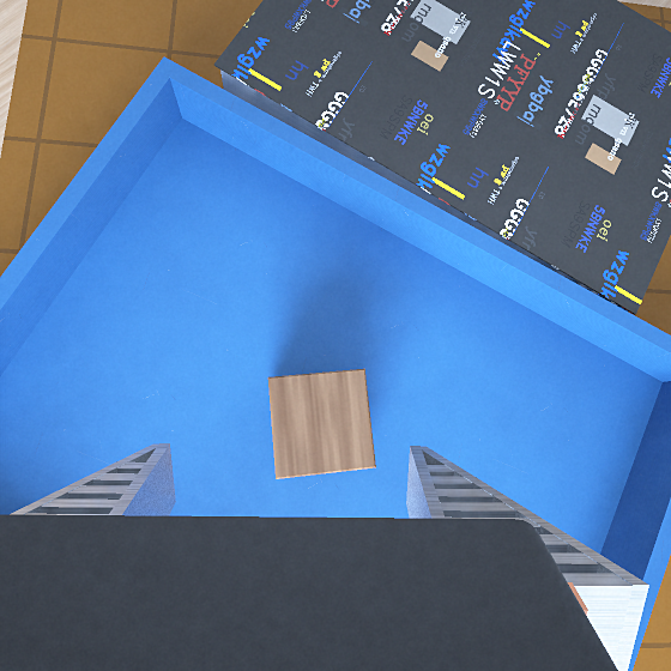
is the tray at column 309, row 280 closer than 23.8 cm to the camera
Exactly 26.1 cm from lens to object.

No.

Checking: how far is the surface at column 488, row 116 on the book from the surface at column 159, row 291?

19.4 cm.

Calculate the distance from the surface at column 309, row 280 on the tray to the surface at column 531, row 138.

13.9 cm.

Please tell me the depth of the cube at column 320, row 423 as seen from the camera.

20.6 cm.

